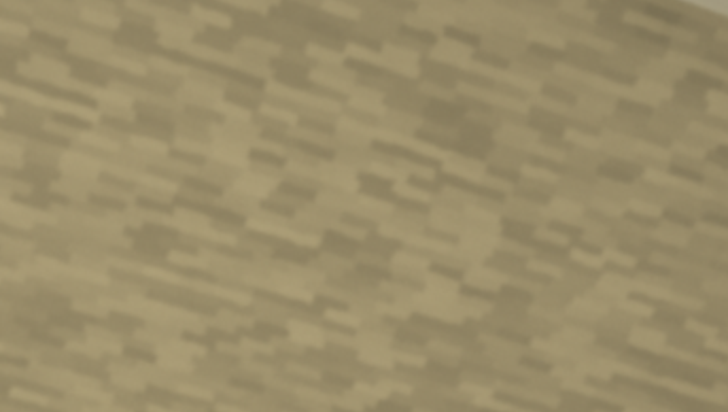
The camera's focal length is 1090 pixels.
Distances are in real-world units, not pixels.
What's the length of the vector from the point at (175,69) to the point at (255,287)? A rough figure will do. 24 cm
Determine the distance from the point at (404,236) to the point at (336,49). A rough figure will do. 20 cm
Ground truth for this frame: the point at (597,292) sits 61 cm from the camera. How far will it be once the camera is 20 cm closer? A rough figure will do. 41 cm
